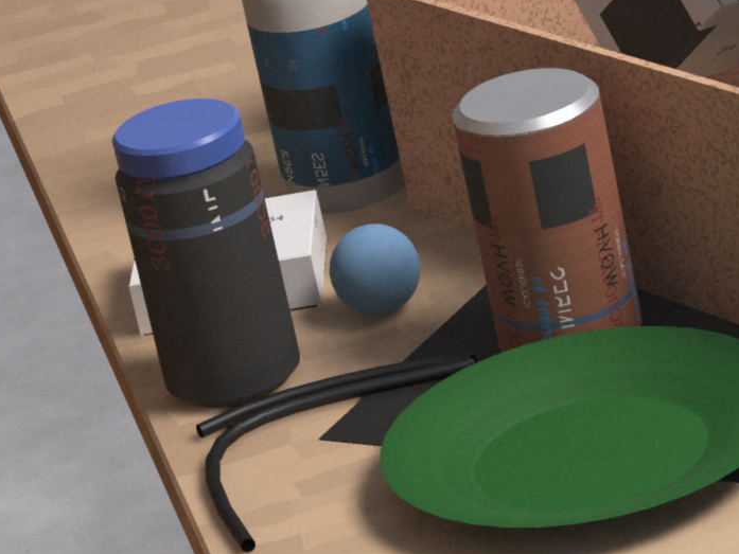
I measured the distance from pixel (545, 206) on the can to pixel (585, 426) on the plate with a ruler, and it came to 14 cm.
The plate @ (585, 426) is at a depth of 250 cm.
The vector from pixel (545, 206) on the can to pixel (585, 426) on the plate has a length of 14 cm.
